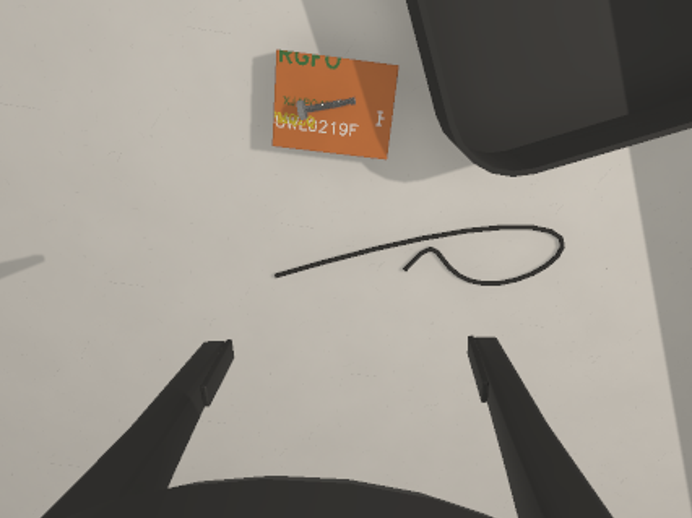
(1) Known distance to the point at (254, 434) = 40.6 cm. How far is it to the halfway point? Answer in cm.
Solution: Going by the figure you gave, it's 20.3 cm.
